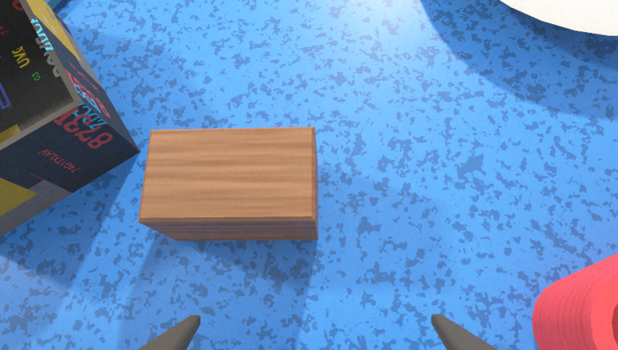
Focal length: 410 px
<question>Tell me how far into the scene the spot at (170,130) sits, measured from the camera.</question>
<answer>15.3cm, roughly.</answer>
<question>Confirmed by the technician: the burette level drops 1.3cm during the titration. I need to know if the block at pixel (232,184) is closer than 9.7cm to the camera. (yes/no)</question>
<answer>No</answer>
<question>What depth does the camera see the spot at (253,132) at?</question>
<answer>15.1cm or so.</answer>
